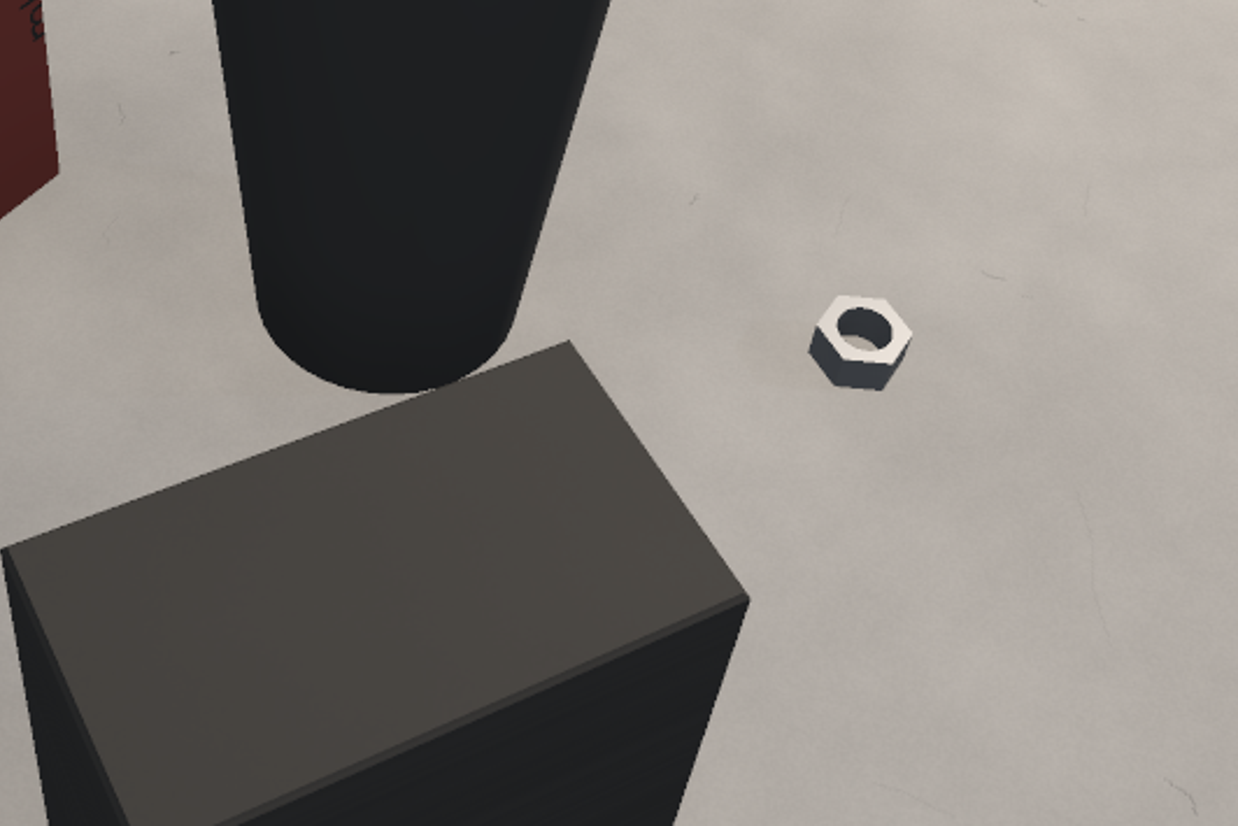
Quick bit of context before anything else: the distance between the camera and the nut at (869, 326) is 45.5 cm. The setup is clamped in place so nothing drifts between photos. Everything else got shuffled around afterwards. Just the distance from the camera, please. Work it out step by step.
Distance = 45.5 cm (given)
No estimate is needed, so the answer is 45.5 cm.
